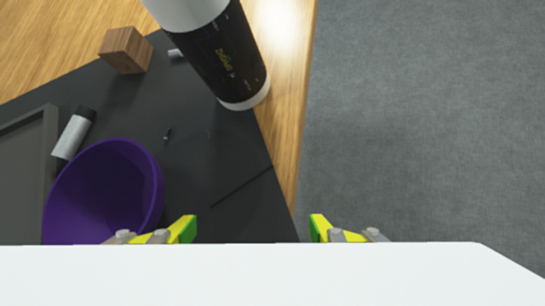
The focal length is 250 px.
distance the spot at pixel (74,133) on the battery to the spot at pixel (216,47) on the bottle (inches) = 9.3
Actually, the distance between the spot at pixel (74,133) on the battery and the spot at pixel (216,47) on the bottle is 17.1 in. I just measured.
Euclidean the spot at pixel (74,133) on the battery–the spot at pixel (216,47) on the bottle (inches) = 17.1
